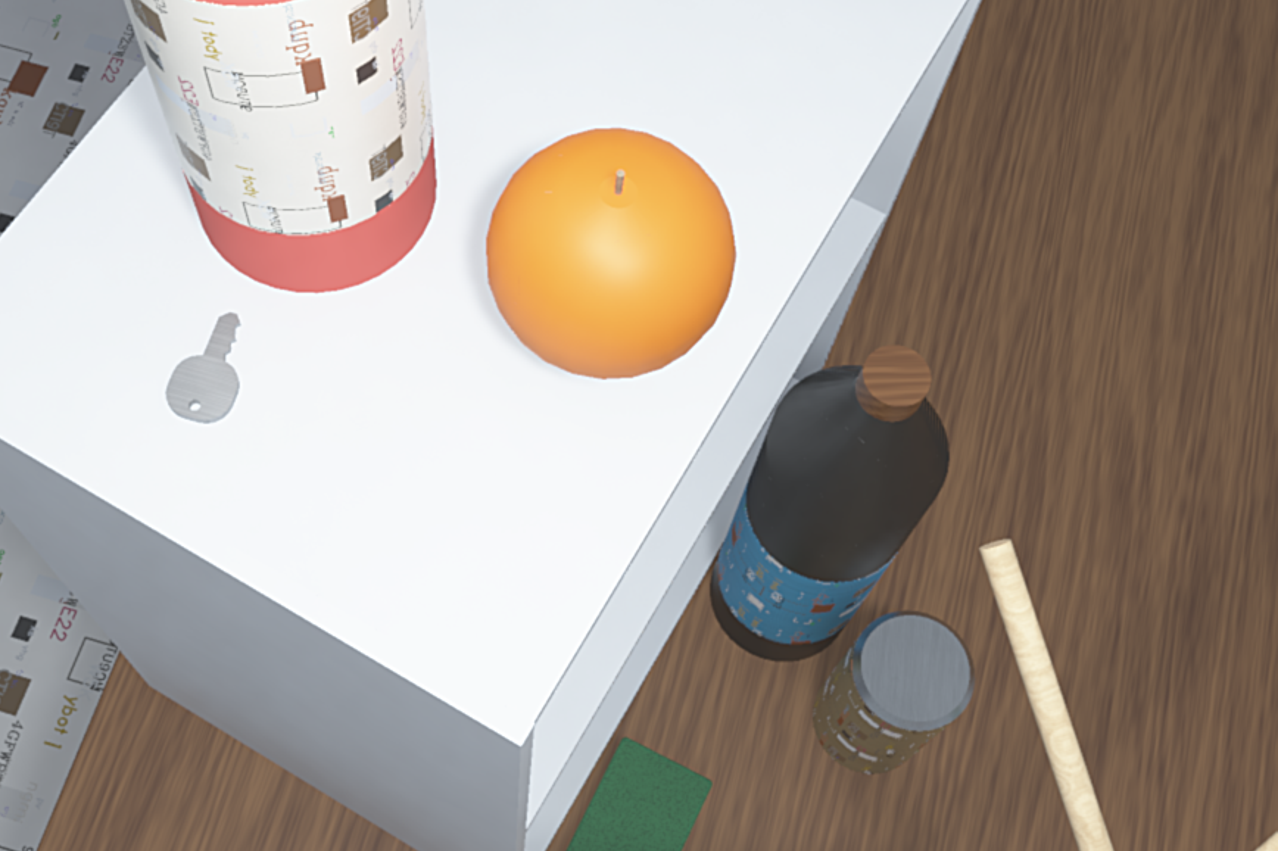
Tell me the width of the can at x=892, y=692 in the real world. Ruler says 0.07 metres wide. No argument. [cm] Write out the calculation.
True size ≈ 7.0 cm (given)
Answer: 7.0 cm
